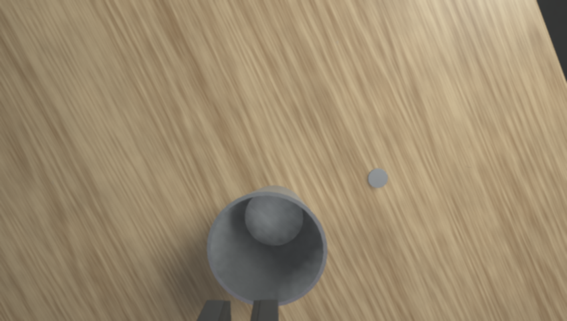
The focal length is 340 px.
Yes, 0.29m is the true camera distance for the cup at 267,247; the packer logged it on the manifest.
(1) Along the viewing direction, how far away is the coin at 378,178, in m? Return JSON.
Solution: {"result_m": 0.284}
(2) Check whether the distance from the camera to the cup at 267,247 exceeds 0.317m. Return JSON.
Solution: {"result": false}
